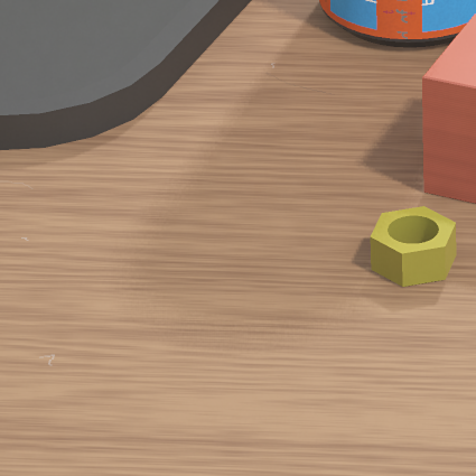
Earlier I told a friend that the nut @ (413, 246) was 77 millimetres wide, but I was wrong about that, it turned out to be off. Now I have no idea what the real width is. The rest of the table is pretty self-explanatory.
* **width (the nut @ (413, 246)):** 21 millimetres.
